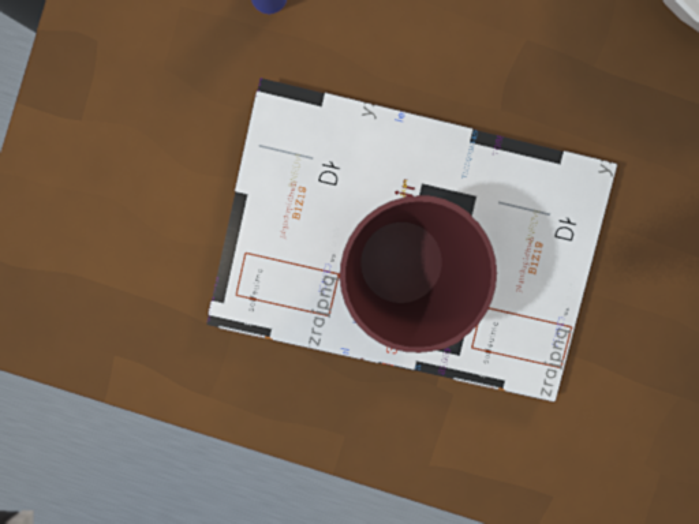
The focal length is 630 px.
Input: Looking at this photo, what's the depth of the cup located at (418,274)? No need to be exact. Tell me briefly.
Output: That's 40 cm.
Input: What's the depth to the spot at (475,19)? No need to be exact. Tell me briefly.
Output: I'd estimate 41 cm.
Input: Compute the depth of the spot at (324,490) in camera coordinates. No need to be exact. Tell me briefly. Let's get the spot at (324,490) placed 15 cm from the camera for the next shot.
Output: Depth: 120 cm.
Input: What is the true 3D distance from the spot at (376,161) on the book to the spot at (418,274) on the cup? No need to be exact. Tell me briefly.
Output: They're about 8 cm apart.
